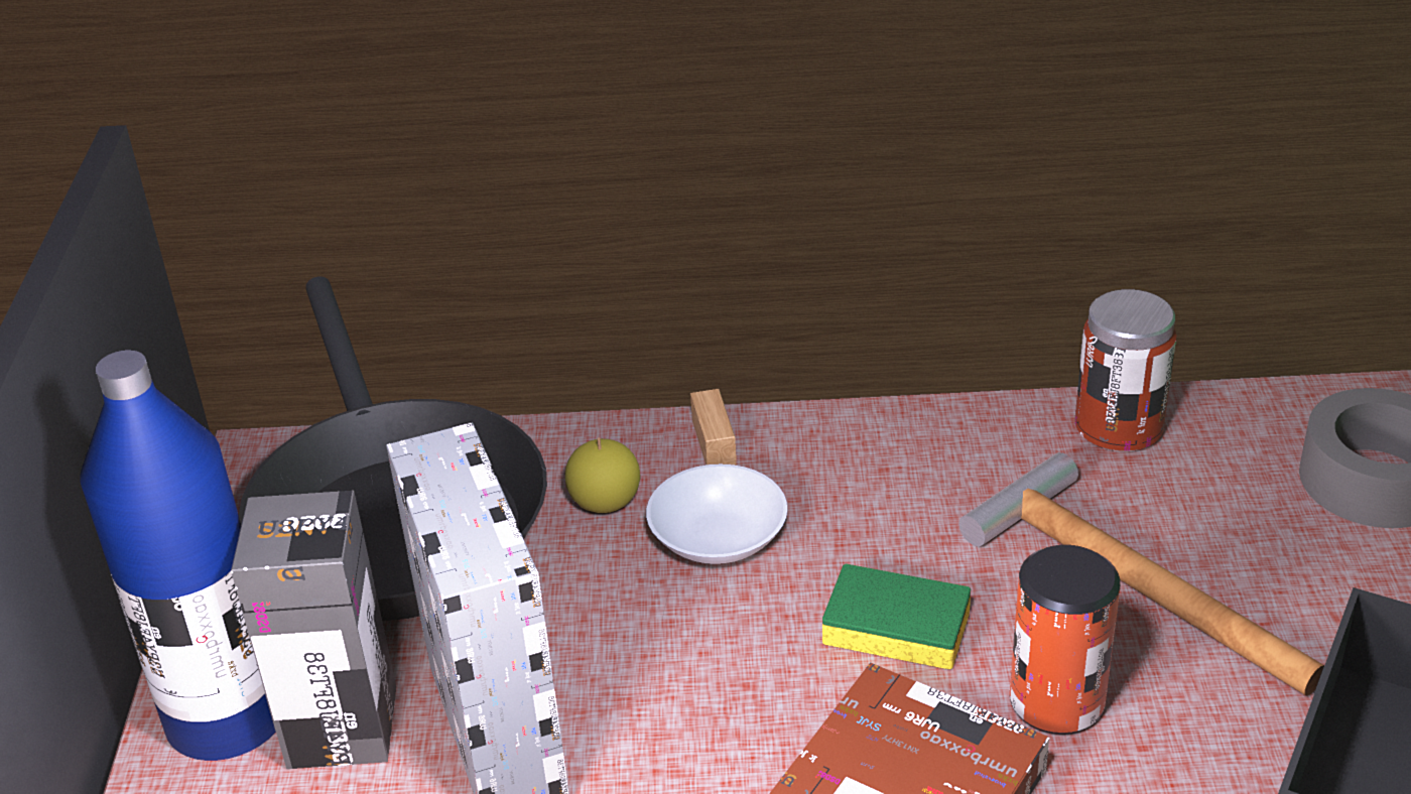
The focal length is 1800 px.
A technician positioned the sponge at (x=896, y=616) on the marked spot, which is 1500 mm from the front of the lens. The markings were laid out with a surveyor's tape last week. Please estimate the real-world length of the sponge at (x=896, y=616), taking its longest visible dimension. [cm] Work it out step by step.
Depth = 150.0 cm (as stated)
Endpoints: (829, 601), (964, 629)
Size in the image = √((964 - 829)² + (629 - 601)²) = 138 px
Actual size = depth × size in the image / focal length = 150.0 × 138 / 1800 = 11.5 cm
